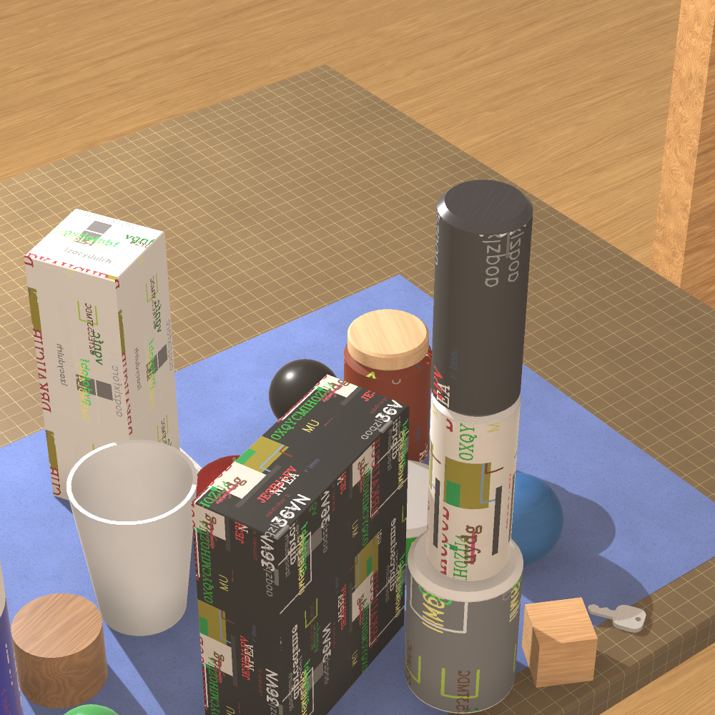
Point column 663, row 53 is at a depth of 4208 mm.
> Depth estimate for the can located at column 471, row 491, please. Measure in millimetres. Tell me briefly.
1222 mm from the camera.
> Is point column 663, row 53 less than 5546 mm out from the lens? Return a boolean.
true
